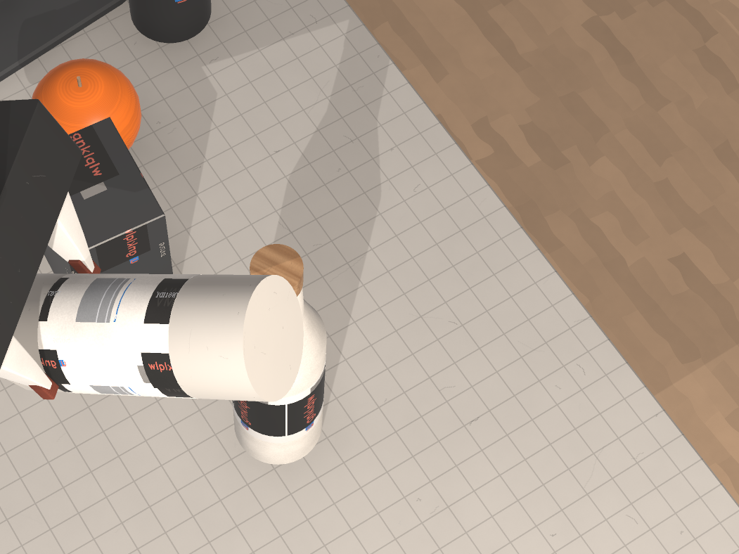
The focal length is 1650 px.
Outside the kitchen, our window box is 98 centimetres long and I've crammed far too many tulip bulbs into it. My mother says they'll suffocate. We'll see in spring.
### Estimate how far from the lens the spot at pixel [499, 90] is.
200.8 centimetres.

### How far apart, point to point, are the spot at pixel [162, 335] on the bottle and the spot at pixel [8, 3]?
57.1 centimetres.

